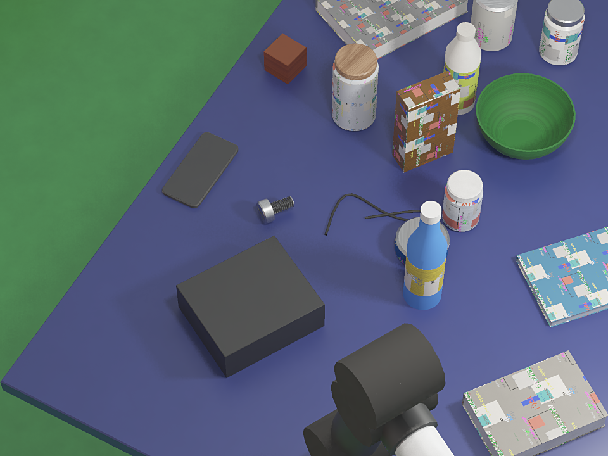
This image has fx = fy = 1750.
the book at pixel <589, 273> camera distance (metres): 2.72
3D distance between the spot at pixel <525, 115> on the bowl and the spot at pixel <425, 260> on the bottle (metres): 0.44
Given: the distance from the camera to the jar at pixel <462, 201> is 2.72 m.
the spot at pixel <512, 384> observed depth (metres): 2.6
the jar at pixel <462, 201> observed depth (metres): 2.72
